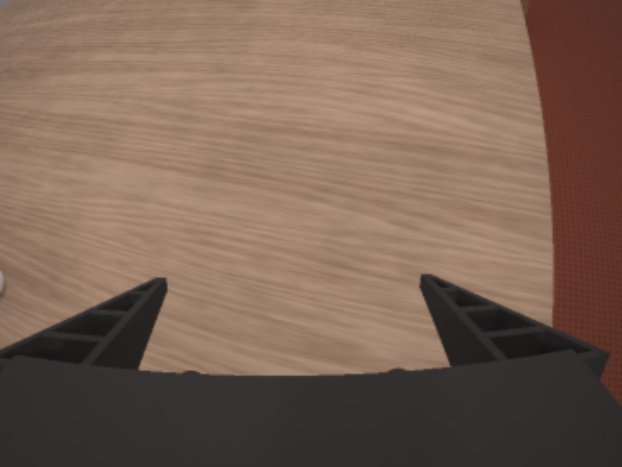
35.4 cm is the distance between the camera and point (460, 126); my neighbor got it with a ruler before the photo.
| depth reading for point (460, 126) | 35.4 cm |
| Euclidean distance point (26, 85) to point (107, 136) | 22 cm |
